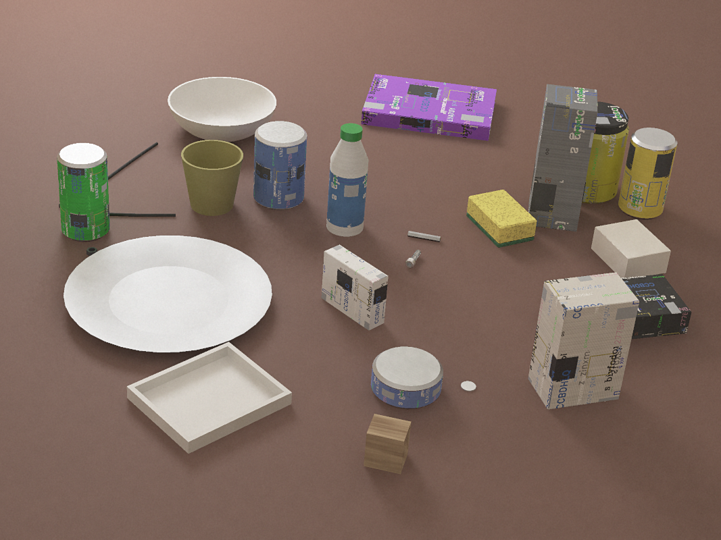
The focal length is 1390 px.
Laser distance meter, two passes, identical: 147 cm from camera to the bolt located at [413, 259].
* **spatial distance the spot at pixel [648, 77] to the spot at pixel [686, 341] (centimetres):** 62
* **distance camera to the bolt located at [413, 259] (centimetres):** 147
